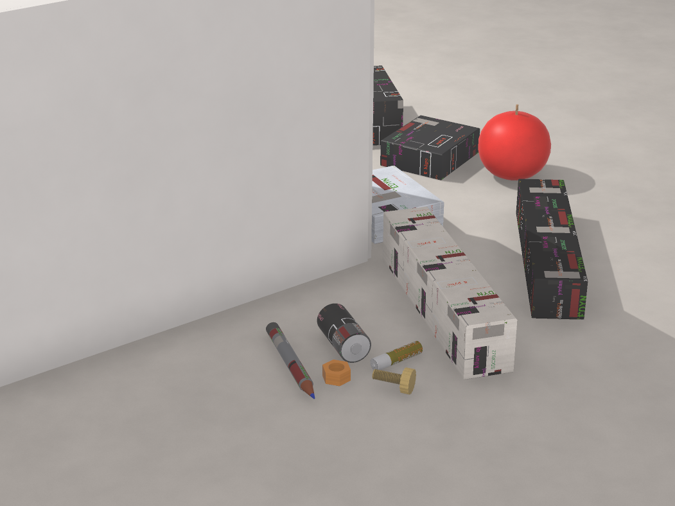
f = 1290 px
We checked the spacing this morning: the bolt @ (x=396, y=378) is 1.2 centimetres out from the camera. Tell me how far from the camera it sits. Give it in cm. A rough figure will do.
I think there's been a mix-up: it looks like 95 centimetres, not 1.2 centimetres.
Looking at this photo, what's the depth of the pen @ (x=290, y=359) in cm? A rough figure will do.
Estimated at 97 centimetres.
